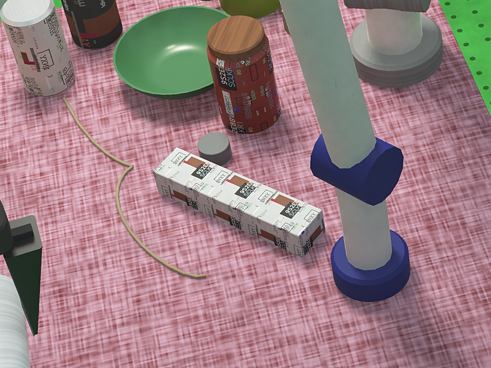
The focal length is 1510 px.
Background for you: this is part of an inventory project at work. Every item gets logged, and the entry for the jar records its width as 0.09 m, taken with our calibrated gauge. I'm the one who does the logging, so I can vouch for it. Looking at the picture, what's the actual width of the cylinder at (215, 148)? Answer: 0.05 m wide.
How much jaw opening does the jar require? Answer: 0.09 m
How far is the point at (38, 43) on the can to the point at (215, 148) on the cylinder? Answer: I get 0.33 m.
